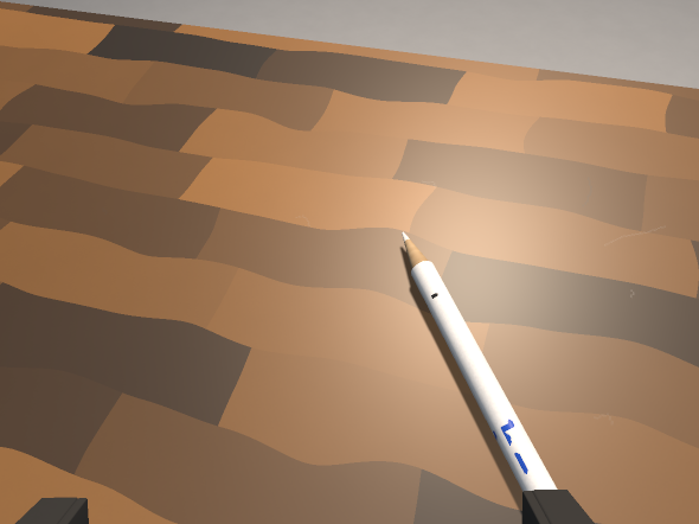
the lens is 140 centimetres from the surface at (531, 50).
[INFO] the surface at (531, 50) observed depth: 140 centimetres
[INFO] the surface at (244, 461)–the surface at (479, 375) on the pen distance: 6 centimetres
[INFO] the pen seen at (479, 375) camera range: 17 centimetres
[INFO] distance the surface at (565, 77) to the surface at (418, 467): 18 centimetres
